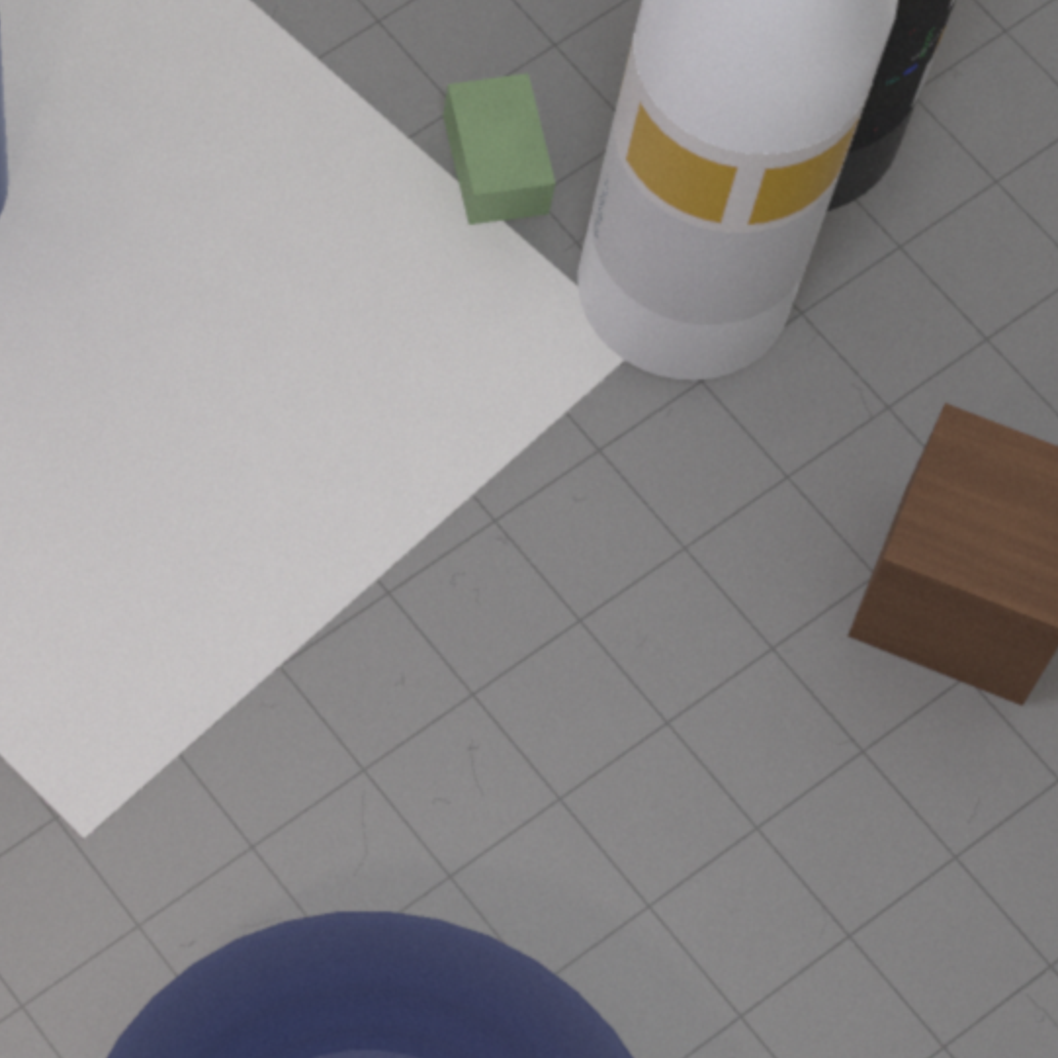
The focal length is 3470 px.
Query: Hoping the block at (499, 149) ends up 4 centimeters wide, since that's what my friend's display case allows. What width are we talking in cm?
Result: 3
